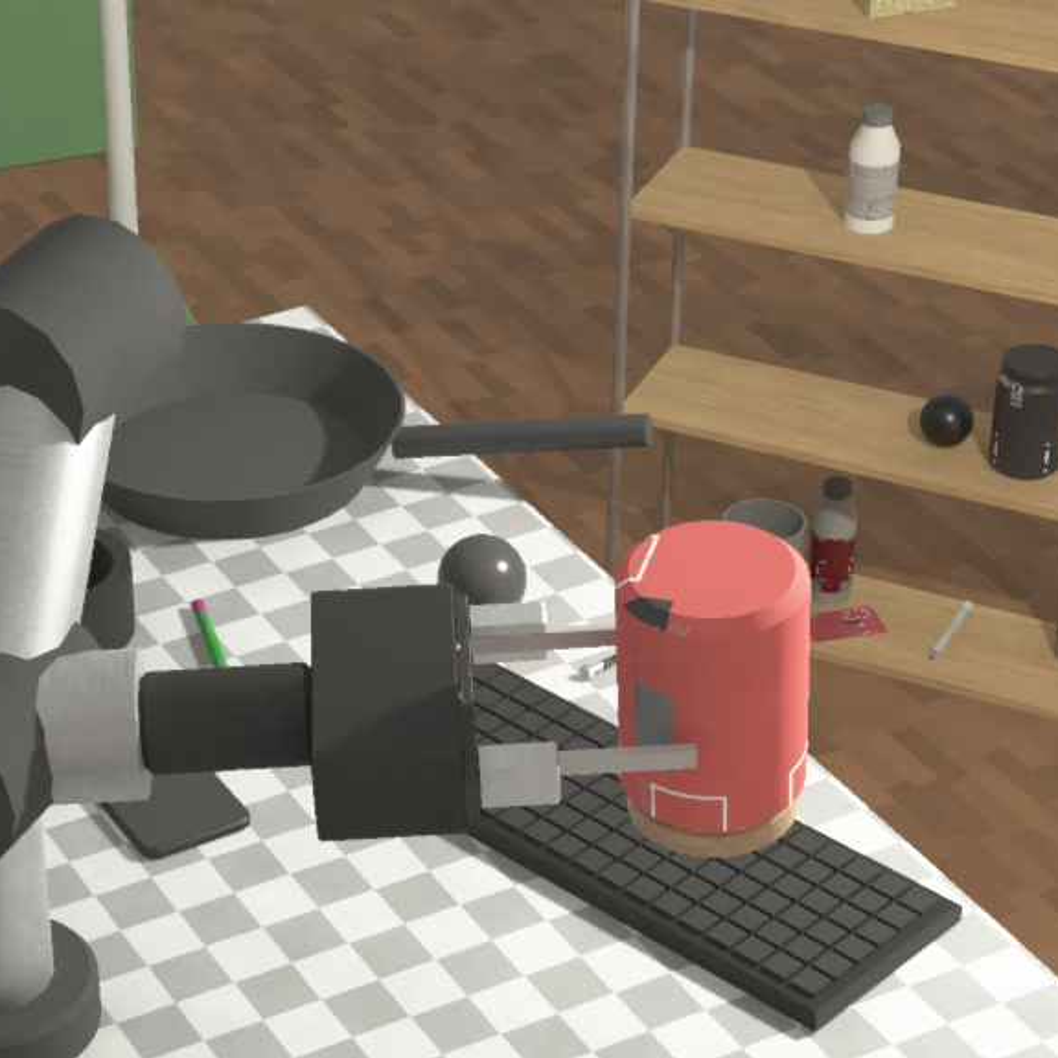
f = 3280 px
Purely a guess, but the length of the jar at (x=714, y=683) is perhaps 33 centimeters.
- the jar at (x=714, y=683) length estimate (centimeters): 15
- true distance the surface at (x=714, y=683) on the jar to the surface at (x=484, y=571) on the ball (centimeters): 66
